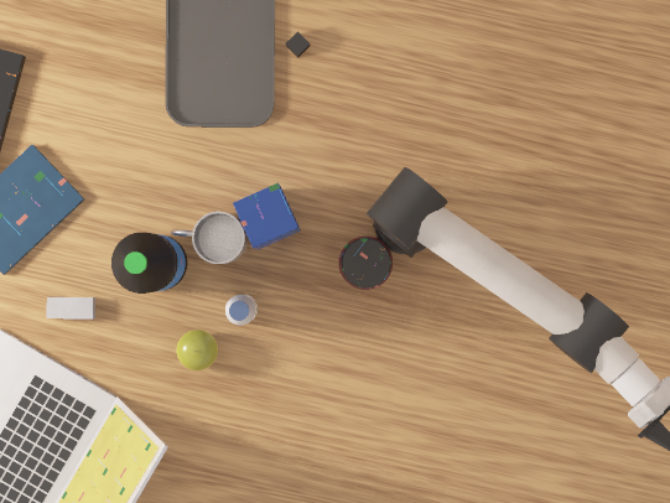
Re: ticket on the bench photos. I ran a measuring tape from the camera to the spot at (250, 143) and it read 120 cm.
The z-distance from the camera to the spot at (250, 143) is 120 cm.
